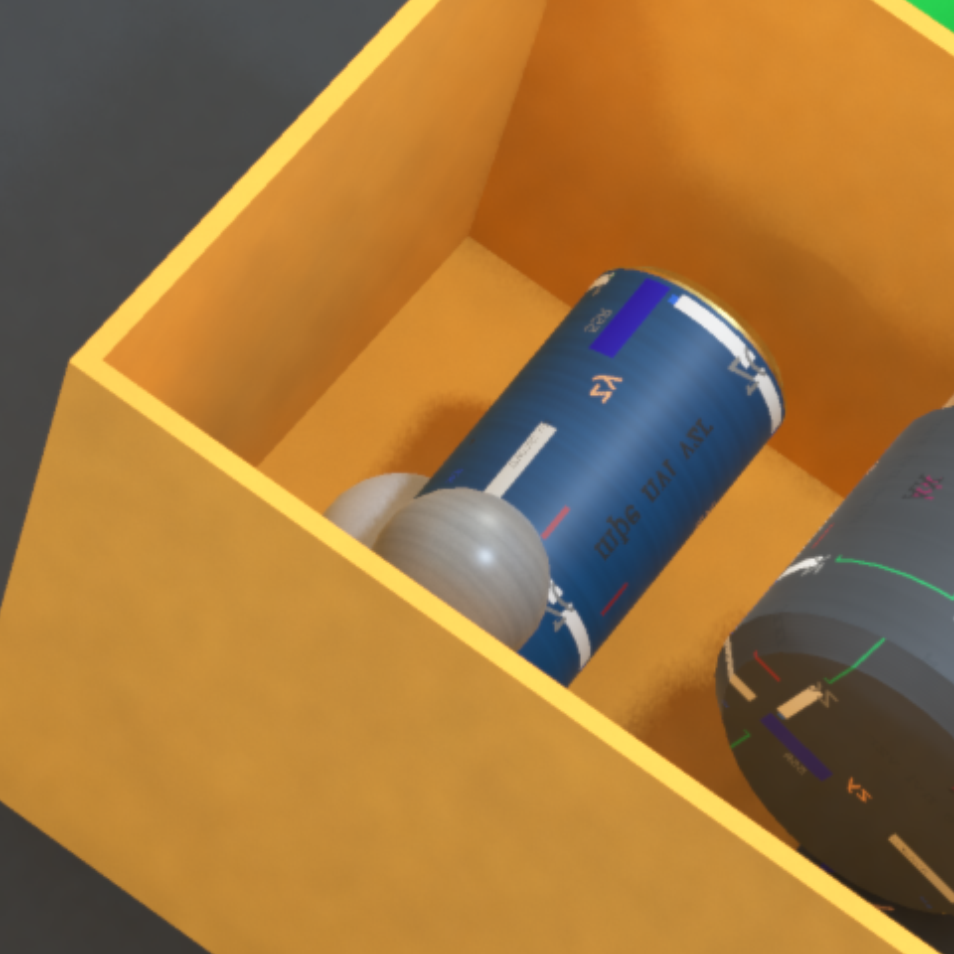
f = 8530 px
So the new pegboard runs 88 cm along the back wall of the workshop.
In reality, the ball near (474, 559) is 4 cm wide.
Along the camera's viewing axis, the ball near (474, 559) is 182 cm out.
